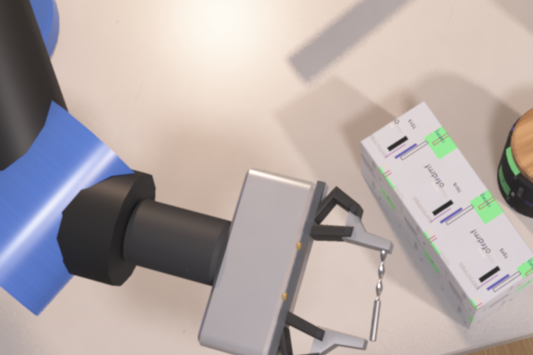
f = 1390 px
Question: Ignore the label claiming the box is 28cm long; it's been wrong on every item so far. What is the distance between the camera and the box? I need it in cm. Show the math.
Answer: Physical size: about 17.7 cm
Endpoints: (386, 124), (508, 302)
Size in pixels = sqrt((508 - 386)^2 + (302 - 124)^2) = 216 px
Depth = focal length * physical size / size in pixels = 1390 * 17.7 / 216 = 113.9 cm
